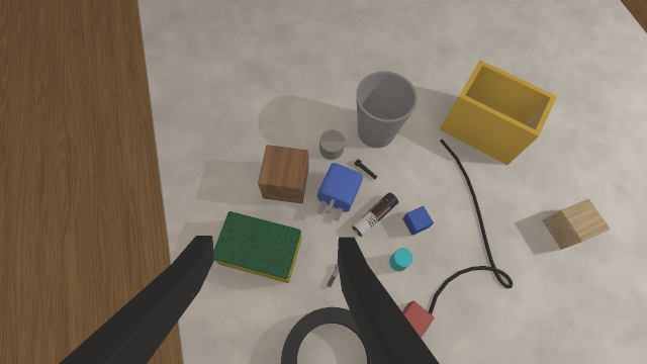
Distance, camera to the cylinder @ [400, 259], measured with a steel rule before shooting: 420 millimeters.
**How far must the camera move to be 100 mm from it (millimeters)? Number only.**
320

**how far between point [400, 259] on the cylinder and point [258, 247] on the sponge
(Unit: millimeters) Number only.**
159

